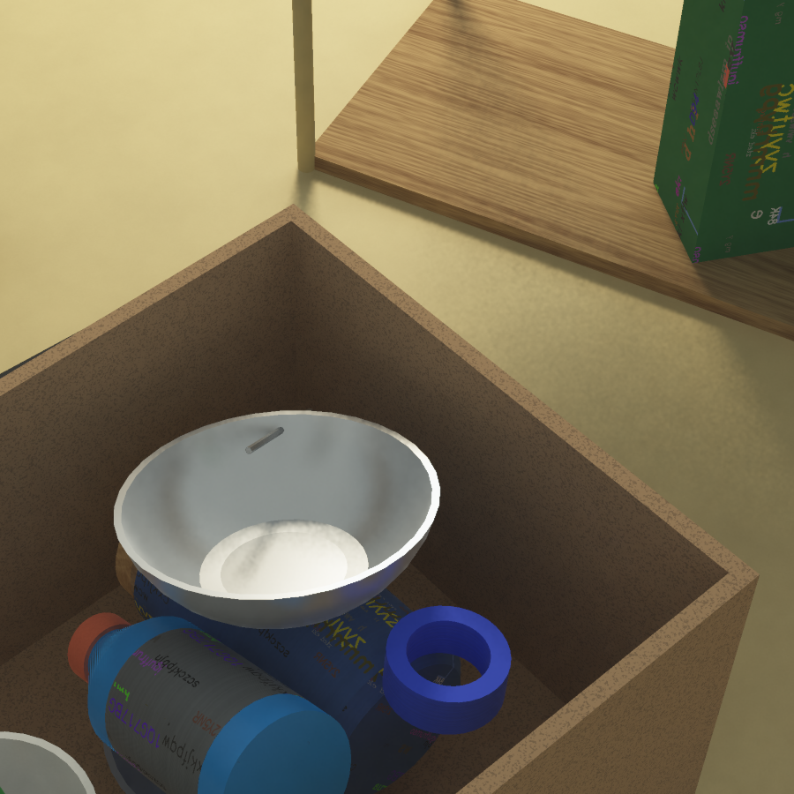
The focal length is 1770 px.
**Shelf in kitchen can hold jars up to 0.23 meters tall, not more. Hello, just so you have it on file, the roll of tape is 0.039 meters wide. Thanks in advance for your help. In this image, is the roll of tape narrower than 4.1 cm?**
Yes

